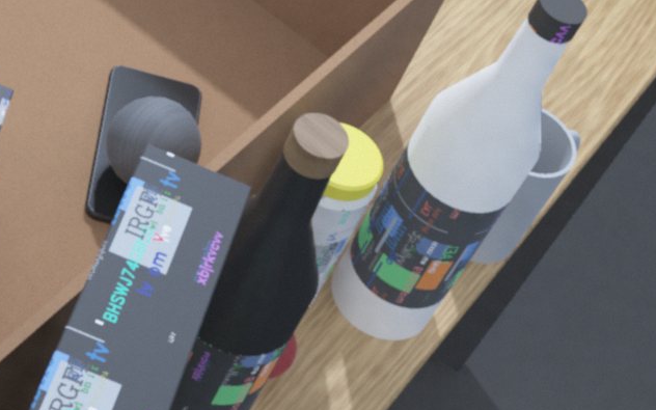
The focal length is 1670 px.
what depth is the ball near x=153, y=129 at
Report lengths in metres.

1.13

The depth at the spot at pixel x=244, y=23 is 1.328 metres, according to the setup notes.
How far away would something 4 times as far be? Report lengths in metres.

5.312

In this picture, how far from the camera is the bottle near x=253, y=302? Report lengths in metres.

0.911

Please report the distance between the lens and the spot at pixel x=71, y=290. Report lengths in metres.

0.907

